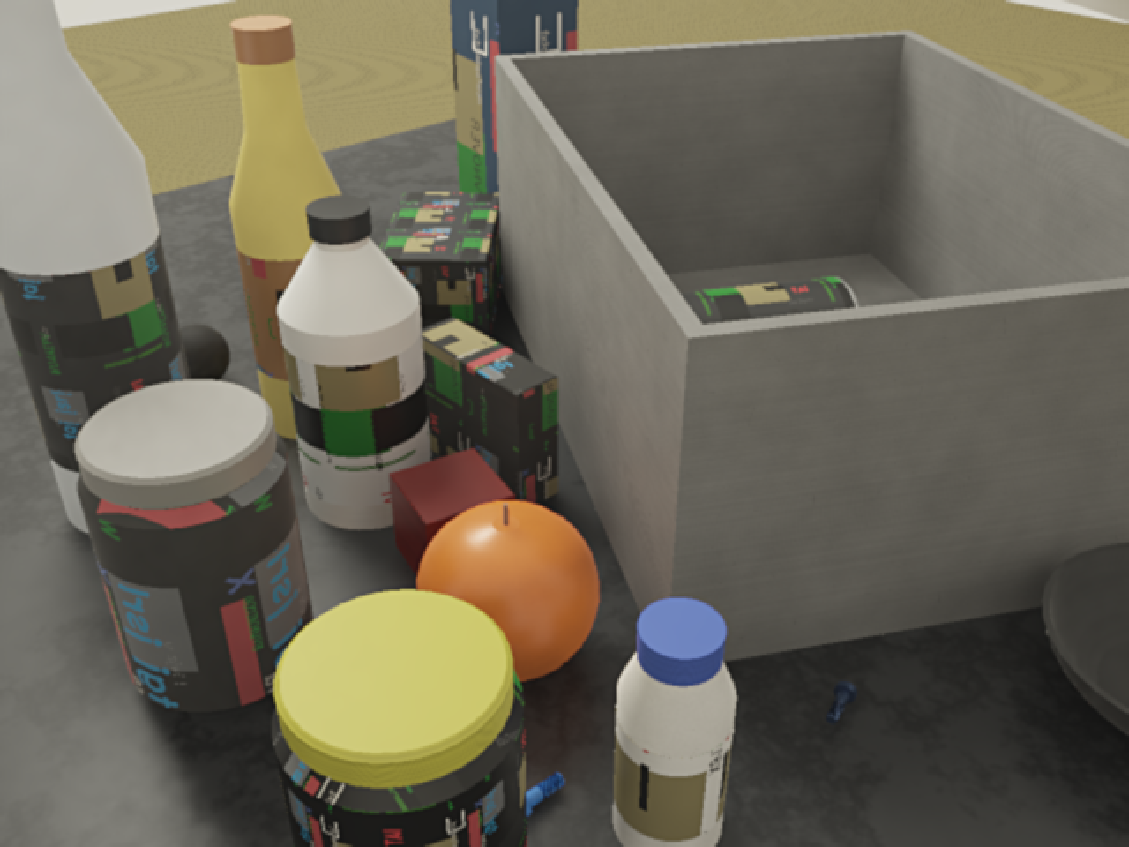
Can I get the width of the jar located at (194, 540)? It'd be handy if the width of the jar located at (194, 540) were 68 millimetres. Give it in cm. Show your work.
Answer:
Depth ≈ 45.6 cm
Endpoints: (102, 573), (297, 517)
Apparent size = √((297 - 102)² + (573 - 517)²) = 203 px
Focal length ≈ 1120 px
Physical size = depth × apparent size / focal length = 45.6 × 203 / 1120 = 8.3 cm
